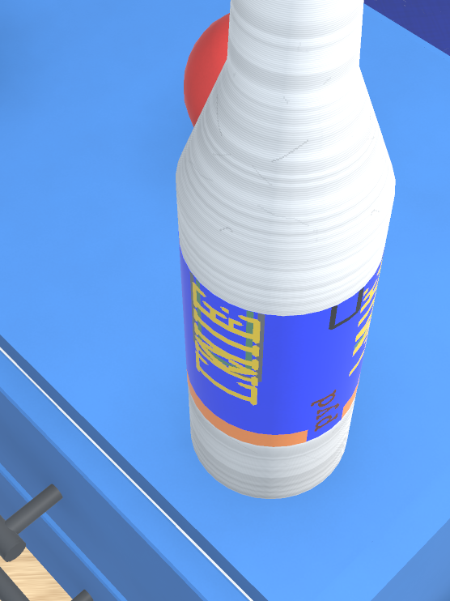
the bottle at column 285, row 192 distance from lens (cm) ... 24.8
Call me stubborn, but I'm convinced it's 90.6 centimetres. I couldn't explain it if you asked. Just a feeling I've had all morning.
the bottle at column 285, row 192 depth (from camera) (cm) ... 24.8
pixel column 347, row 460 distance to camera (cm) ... 37.9
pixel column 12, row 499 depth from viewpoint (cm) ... 55.7
